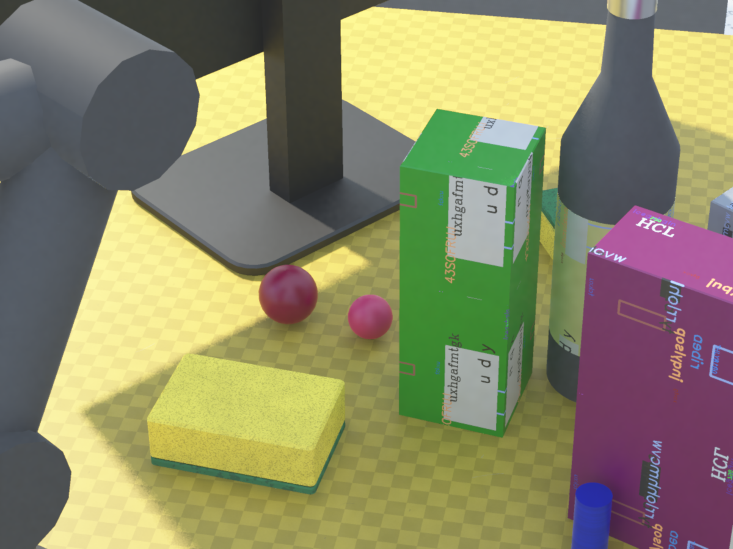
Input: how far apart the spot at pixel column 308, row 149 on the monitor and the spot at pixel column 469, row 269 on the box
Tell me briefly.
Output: They're about 307 millimeters apart.
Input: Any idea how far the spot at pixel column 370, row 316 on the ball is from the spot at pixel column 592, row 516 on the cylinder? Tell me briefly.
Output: I'd say 257 millimeters.
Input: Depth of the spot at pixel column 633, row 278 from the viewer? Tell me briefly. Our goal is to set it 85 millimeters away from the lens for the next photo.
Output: Maybe 1051 millimeters.
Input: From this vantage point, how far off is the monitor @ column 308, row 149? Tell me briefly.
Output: Looks like 1445 millimeters.
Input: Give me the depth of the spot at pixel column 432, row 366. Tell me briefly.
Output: 1229 millimeters, roughly.
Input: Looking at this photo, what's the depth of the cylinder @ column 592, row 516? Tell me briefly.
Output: 1126 millimeters.
